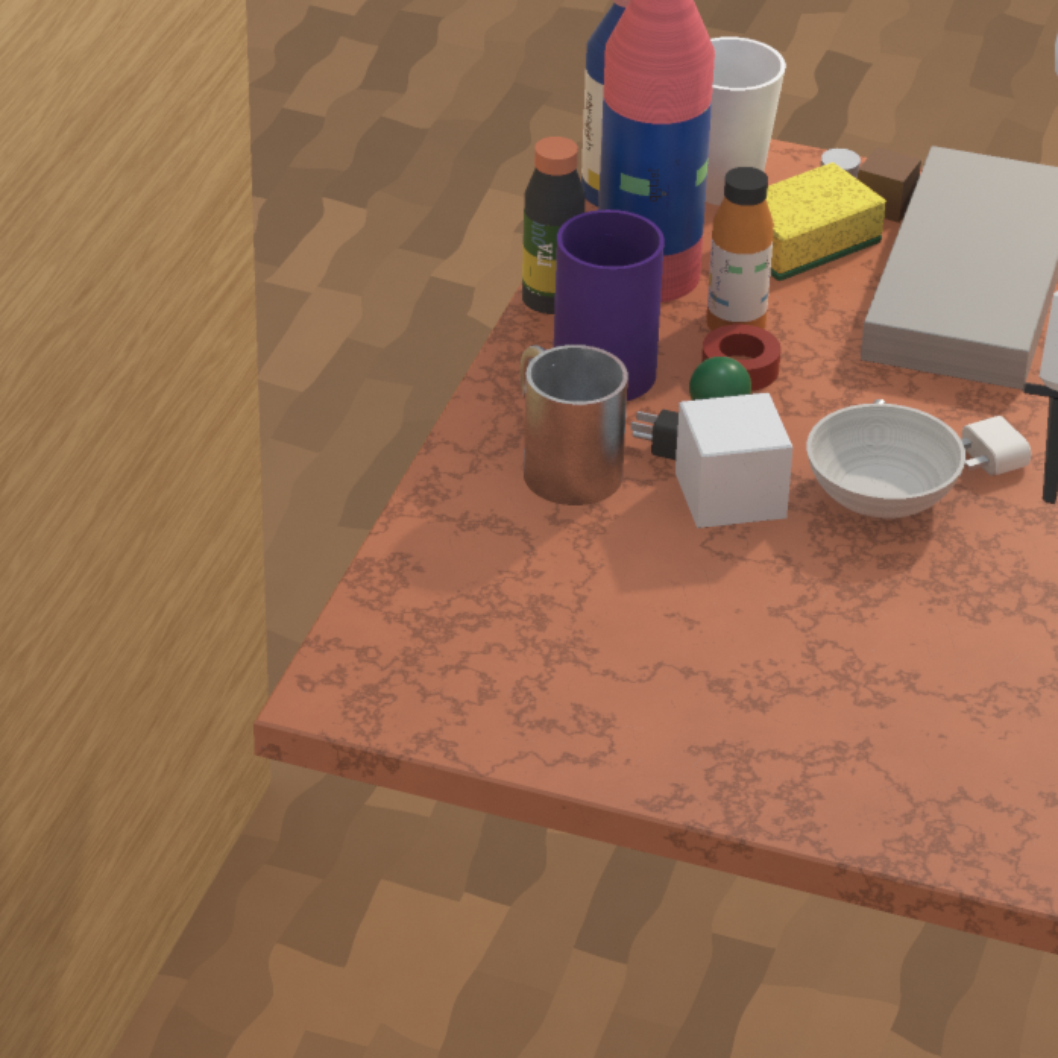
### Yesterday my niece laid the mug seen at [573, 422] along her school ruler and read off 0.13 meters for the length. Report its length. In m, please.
0.13 meters.

